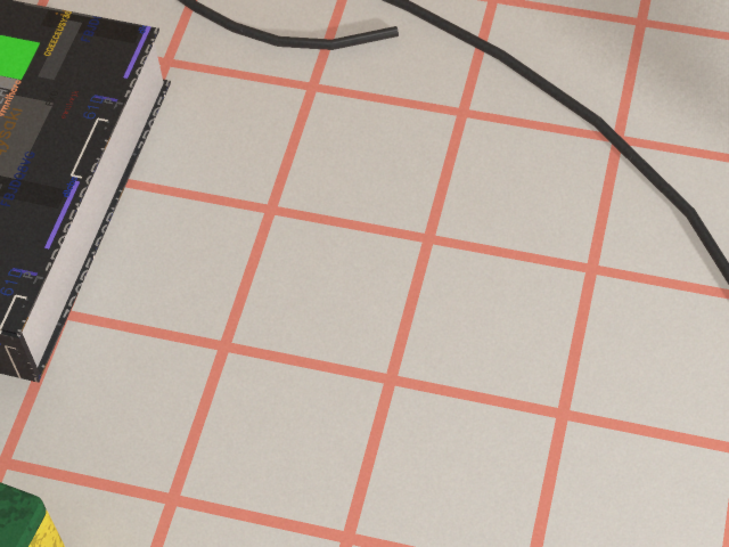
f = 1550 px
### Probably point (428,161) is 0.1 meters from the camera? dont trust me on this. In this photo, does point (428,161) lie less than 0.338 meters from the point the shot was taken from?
No

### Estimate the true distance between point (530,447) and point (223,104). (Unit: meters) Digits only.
0.158

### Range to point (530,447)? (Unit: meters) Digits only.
0.44

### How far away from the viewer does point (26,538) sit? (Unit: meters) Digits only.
0.398

